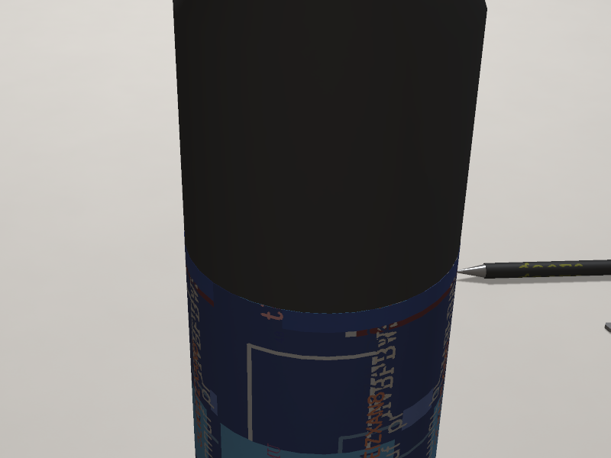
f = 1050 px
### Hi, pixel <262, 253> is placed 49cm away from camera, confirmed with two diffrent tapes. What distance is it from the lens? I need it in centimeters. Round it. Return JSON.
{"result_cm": 49}

